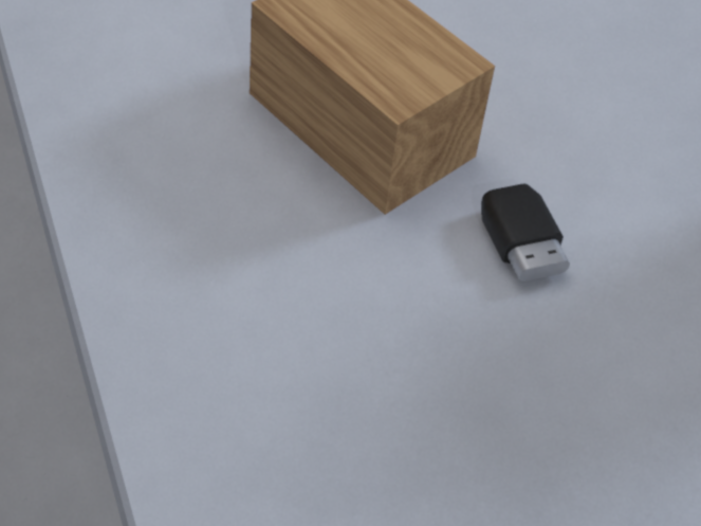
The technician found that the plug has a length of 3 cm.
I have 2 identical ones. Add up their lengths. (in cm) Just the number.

6

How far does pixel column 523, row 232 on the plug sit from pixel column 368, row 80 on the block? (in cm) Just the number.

6.2

